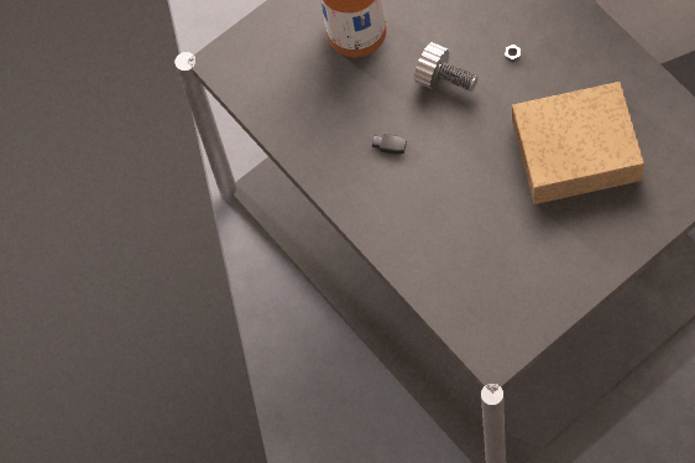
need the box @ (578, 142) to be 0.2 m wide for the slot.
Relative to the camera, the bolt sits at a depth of 1.8 m.
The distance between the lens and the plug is 1.8 m.
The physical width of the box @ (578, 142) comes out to 0.1 m.
